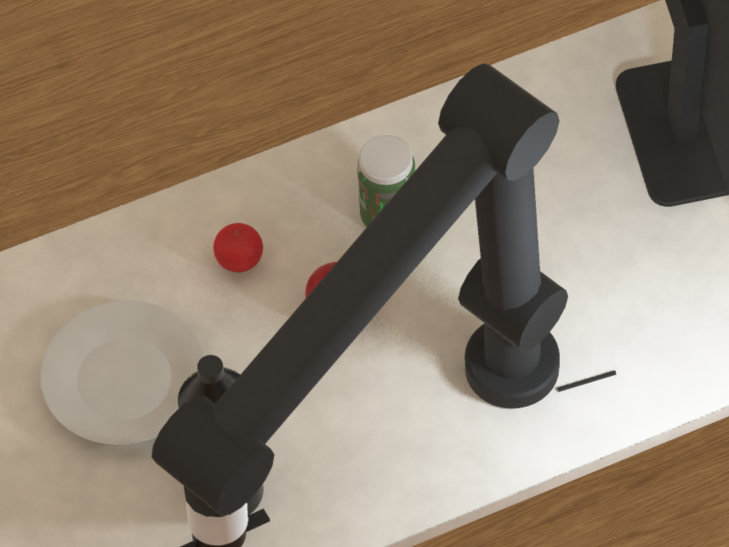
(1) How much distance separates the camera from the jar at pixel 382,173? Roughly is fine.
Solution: 4.1 m
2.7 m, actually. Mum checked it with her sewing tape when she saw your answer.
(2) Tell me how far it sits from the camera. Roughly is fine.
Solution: 2.7 m
